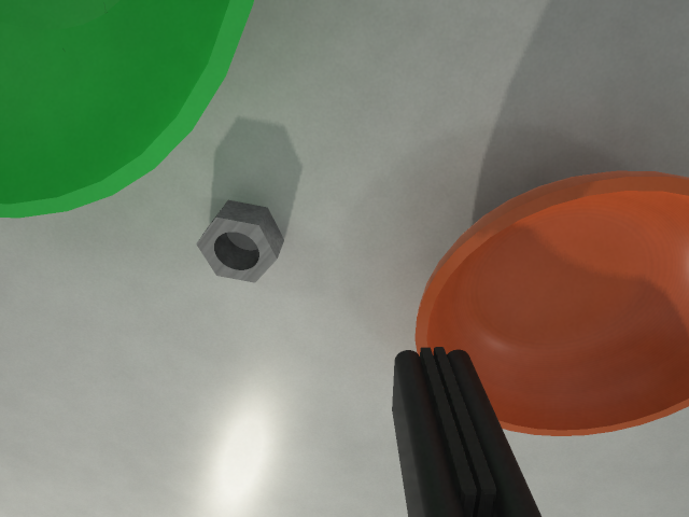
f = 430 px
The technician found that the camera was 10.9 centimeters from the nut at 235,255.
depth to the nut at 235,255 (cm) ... 10.9
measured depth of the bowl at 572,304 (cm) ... 10.9
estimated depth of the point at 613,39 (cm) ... 7.9
